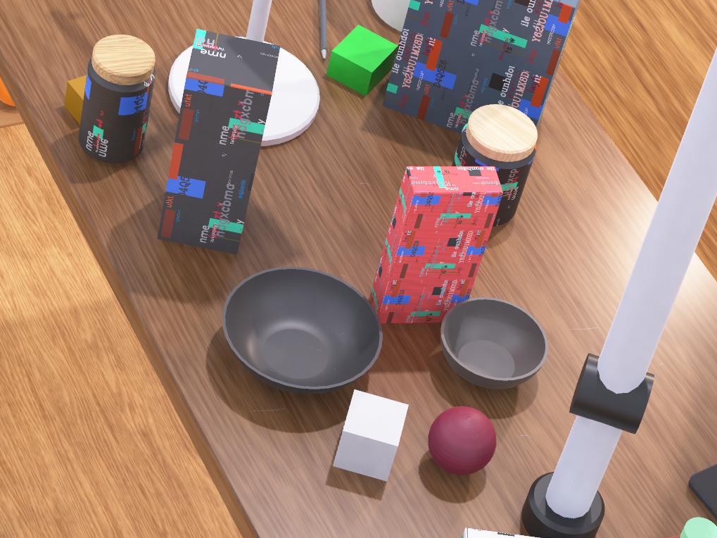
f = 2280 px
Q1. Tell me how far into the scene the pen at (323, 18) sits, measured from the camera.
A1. 2.48 metres.

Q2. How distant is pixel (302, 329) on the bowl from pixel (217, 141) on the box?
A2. 0.2 metres.

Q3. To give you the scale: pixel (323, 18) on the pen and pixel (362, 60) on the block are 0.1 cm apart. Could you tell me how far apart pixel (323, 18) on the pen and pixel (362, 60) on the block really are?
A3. 0.1 cm can't be right. It looks like about 0.1 metres.

